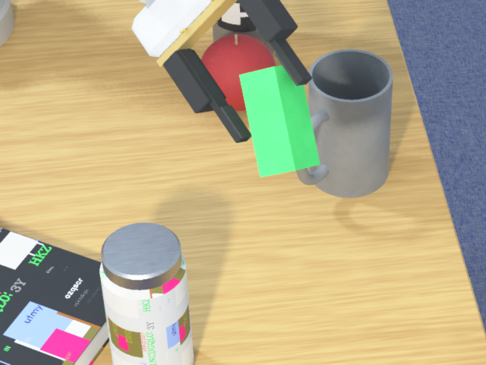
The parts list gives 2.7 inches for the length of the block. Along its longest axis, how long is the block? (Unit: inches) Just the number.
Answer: 2.7
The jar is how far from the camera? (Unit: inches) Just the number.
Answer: 41.2
